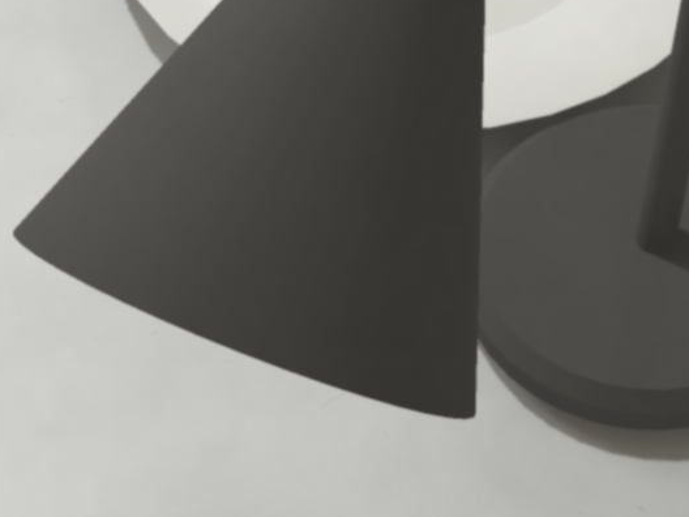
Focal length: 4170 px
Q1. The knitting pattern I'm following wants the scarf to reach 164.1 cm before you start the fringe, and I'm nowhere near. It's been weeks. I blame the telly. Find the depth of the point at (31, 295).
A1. That's 121.7 cm.

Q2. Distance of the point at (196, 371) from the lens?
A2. The depth is 120 cm.

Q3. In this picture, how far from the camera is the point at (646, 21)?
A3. It's 125.5 cm away.

